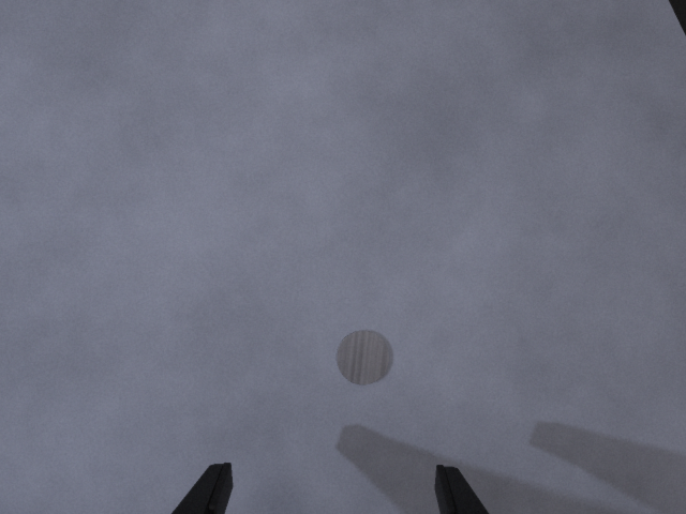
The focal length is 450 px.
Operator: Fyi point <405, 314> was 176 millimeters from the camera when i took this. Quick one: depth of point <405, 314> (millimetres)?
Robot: 176
